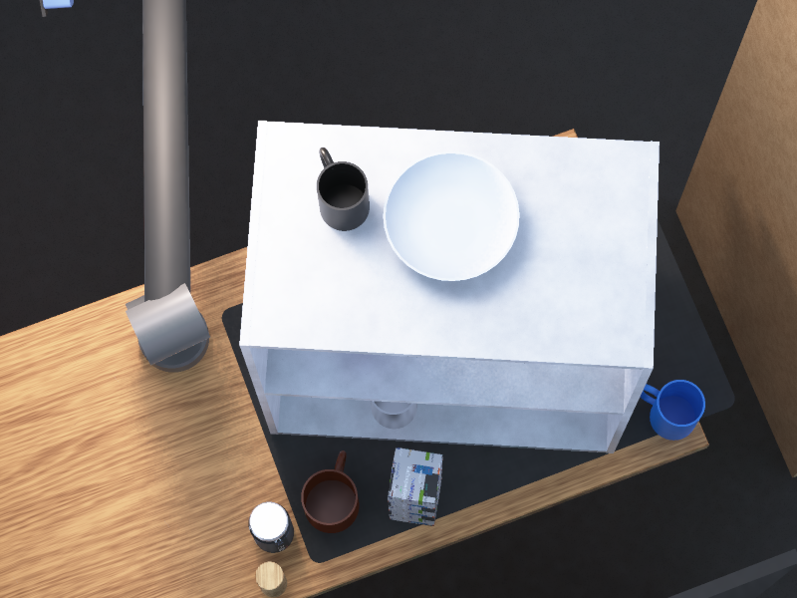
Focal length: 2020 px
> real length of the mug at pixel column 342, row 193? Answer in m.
0.09
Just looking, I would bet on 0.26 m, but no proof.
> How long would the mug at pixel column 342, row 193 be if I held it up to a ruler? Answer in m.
0.09
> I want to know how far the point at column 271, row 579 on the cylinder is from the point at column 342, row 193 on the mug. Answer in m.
0.65
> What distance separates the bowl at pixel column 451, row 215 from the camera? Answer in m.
2.62
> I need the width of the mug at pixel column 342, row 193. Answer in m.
0.07
